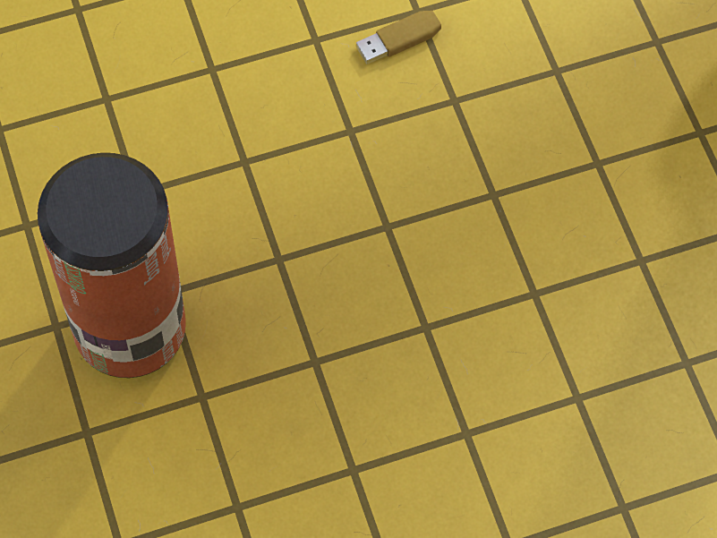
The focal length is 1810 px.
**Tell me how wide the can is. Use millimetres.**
51

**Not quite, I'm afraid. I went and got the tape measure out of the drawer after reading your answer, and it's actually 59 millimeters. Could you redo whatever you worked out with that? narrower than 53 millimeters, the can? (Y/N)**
N

